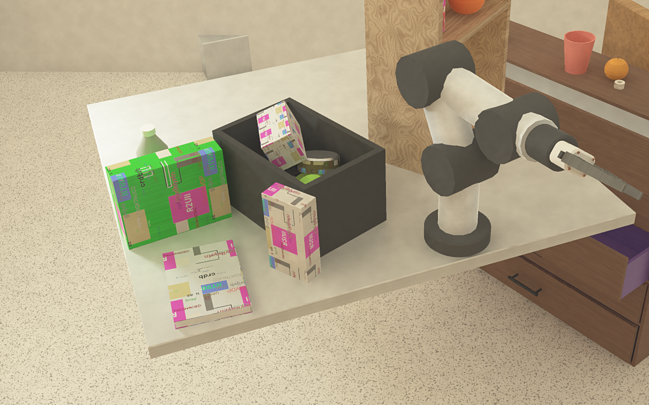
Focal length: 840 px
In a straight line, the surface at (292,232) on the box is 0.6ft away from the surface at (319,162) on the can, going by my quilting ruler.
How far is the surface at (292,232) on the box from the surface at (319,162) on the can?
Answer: 0.6ft
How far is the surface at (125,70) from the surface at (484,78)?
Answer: about 8.1ft
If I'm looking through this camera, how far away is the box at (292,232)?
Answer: about 4.6ft
